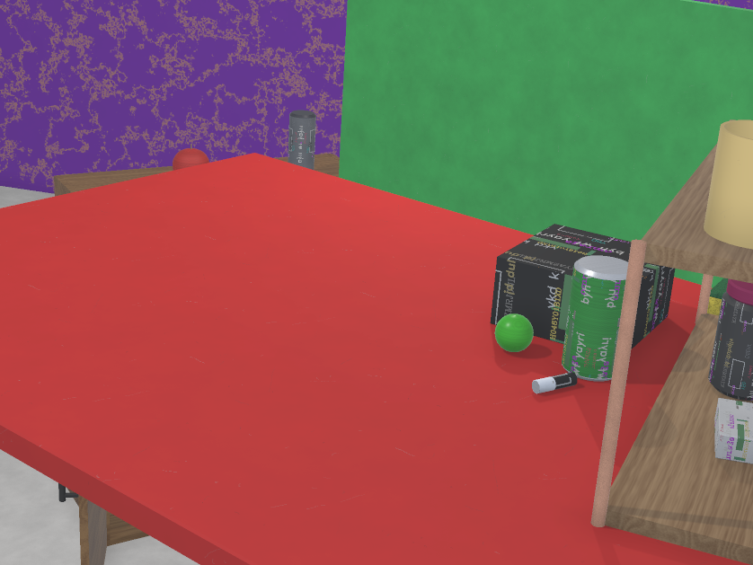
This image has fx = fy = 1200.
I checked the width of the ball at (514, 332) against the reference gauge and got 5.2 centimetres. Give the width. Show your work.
True span ≈ 5.2 cm, as given
No estimate is needed, so the answer is 5.2 cm.
